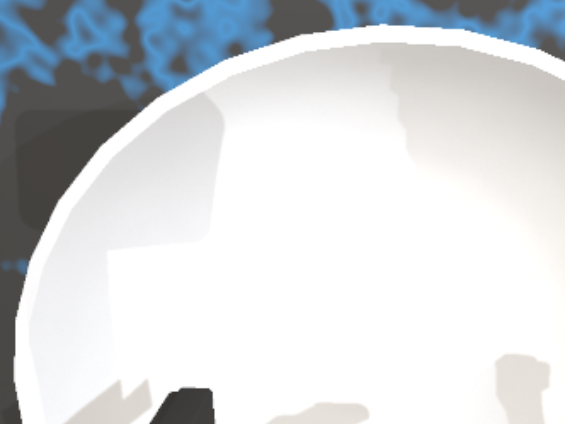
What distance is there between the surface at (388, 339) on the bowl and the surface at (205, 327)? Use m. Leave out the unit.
0.062

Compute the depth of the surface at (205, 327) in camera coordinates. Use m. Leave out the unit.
0.188

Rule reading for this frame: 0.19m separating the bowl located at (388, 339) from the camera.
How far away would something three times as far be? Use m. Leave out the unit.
0.57

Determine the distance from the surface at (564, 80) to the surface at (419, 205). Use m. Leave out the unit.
0.071

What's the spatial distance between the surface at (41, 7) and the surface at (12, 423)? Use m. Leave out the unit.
0.144

